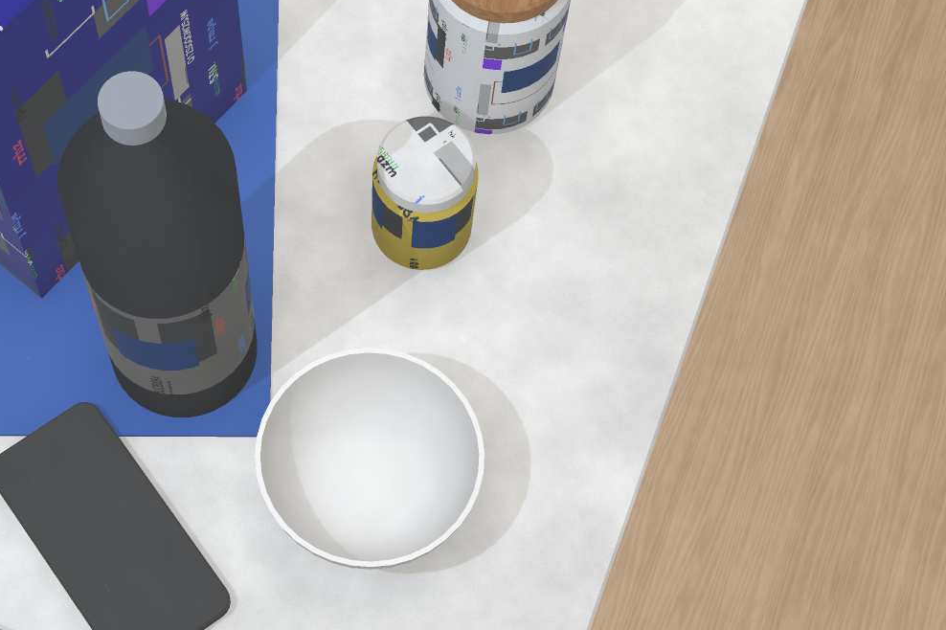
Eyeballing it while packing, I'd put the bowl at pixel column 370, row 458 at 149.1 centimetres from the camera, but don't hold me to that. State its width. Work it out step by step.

Depth: about 111.4 cm
Opposite edges: (290, 536), (449, 378)
Size in the image = sqrt((449 - 290)^2 + (536 - 378)^2) = 224 px
Focal length: about 1970 px
Real size = depth * size in the image / focal length = 111.4 * 224 / 1970 = 12.7 cm
